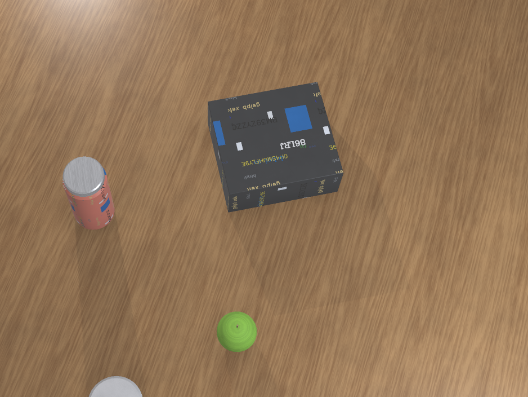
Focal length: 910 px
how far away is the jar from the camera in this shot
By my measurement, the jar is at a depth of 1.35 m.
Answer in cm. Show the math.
Distance = 135.0 cm (as stated)
No estimate is needed, so the answer is 135.0 cm.
